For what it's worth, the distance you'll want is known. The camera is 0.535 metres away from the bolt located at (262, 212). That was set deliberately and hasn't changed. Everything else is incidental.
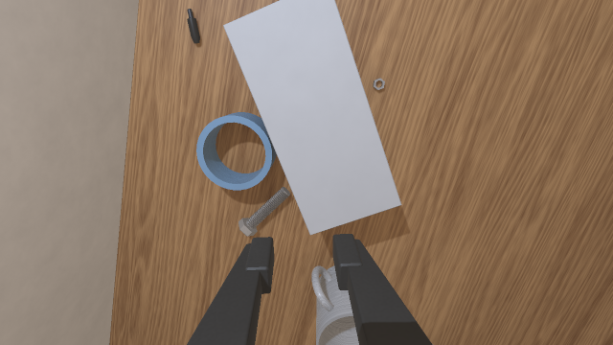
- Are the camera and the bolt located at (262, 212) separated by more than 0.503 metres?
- Yes.
